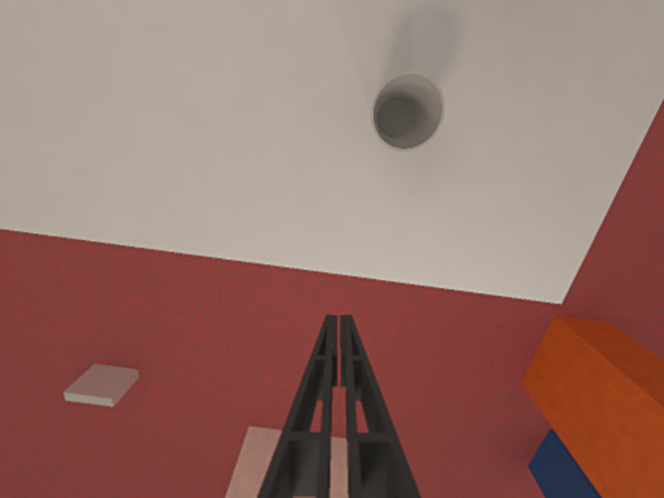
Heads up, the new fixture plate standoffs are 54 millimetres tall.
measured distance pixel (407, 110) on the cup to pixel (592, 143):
258 millimetres
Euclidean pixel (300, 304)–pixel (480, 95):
1348 millimetres
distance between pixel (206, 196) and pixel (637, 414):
1649 millimetres
